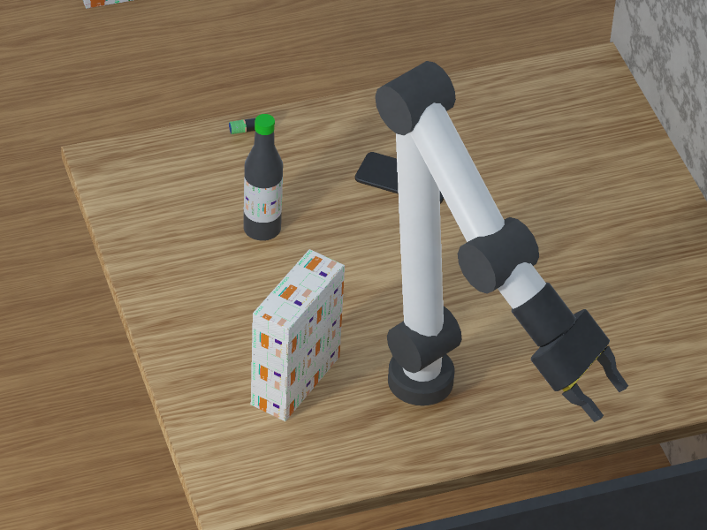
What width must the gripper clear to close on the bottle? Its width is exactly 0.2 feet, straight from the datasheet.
0.2 feet

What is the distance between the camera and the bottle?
14.6 feet

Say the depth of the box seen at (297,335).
13.7 feet

